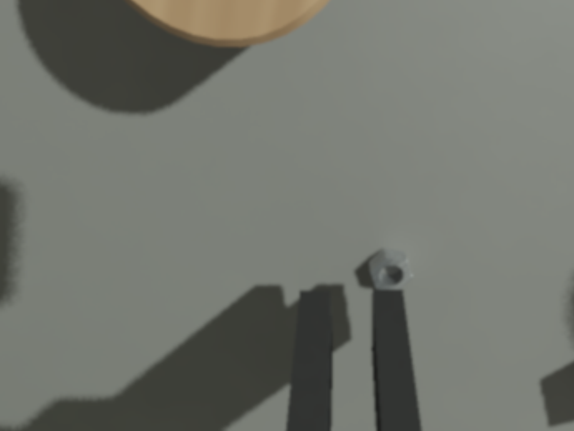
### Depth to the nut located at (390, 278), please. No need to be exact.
About 14 cm

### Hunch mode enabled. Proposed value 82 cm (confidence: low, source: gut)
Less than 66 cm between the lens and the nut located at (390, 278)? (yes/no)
Yes

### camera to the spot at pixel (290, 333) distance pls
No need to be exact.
About 15 cm

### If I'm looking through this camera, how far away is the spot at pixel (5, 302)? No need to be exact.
About 15 cm

